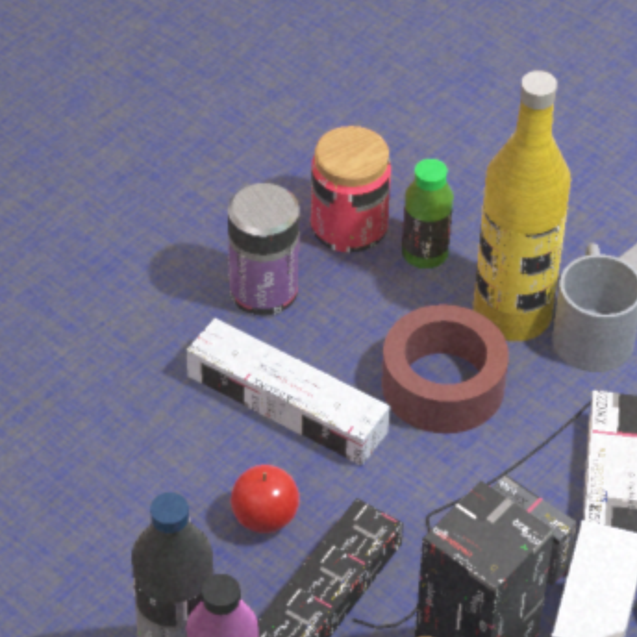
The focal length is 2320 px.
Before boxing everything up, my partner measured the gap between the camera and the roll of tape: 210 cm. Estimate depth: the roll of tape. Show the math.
Depth = 210.0 cm (as stated)
There's nothing to calculate: the depth is 210.0 cm.
